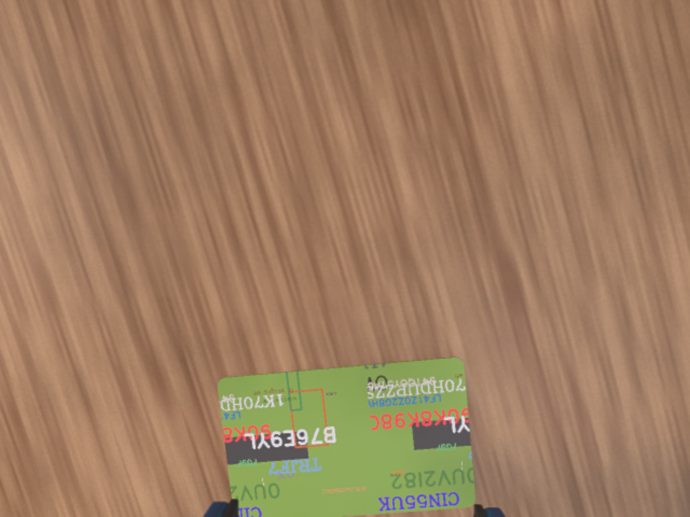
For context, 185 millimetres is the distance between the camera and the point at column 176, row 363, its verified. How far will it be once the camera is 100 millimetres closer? 85 millimetres.
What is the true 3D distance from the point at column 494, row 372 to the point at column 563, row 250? ~49 millimetres.
